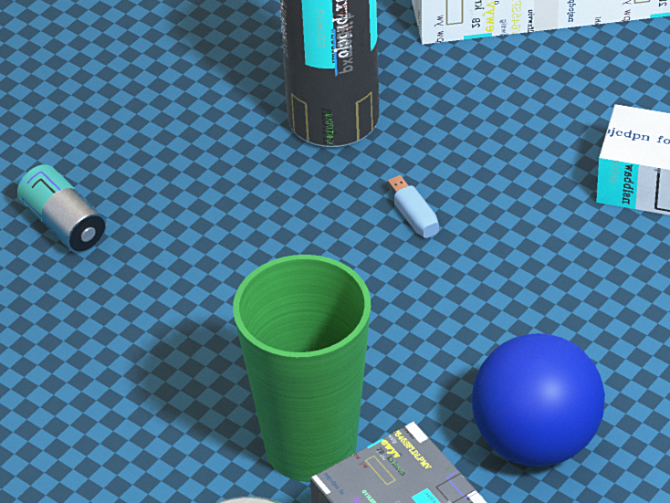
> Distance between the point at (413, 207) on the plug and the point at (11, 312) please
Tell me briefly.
Close to 0.23 m.
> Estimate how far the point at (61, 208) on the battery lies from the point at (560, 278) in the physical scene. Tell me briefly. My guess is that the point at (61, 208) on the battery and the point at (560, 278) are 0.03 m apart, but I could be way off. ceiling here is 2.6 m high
Looks like 0.27 m.
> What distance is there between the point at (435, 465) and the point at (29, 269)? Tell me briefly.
Roughly 0.31 m.
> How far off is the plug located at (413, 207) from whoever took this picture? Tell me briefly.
About 1.43 m from the camera.
